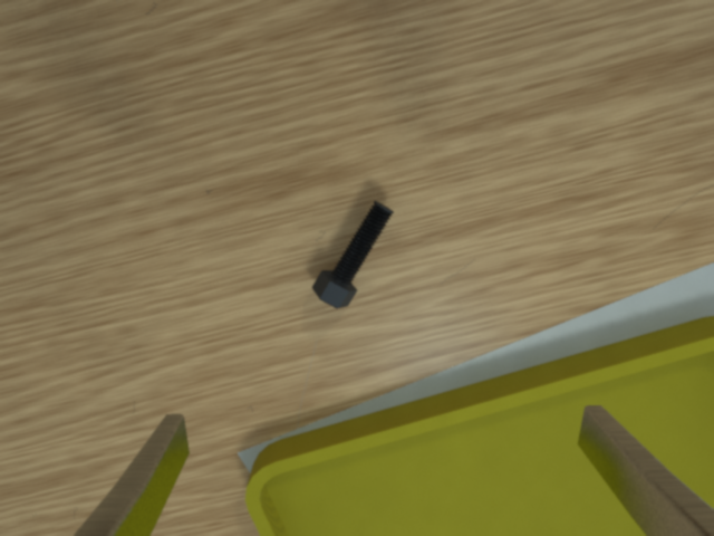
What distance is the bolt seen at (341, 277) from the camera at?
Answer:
I'd say 183 mm.
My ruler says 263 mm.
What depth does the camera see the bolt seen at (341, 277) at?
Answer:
263 mm.
